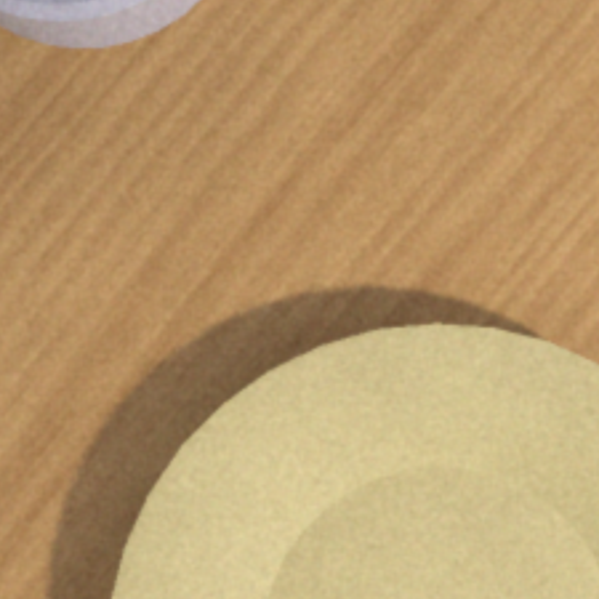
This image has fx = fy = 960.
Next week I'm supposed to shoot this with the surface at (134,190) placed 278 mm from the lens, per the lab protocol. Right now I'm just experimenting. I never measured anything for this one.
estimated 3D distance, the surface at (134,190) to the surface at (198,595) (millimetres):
111
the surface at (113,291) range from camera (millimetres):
277
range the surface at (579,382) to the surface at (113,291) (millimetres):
129
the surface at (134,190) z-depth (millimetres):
280
